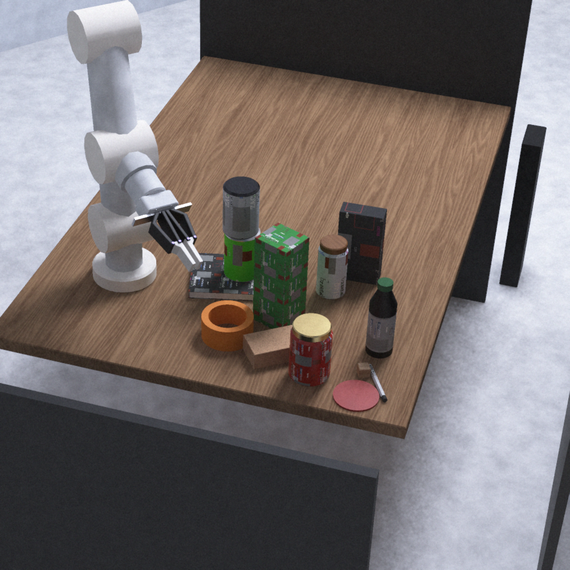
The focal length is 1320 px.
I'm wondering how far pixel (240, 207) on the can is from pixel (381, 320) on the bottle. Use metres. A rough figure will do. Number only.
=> 0.4
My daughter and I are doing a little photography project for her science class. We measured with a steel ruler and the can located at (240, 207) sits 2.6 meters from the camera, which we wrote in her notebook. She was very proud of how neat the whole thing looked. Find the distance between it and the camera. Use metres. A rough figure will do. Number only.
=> 2.6
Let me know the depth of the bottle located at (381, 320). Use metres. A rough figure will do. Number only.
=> 2.5
